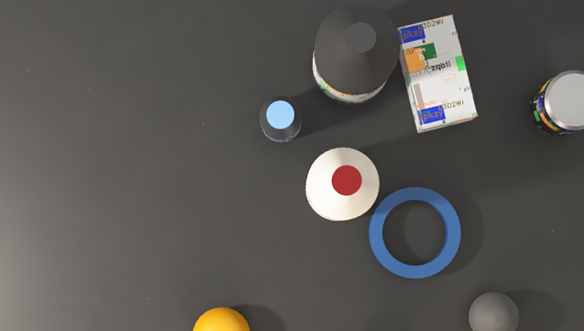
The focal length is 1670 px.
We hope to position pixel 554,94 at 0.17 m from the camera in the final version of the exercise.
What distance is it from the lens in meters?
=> 1.83
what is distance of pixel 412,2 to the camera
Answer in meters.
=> 1.95
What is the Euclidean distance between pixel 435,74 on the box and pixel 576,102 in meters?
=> 0.16
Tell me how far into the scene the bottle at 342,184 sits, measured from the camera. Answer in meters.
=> 1.64
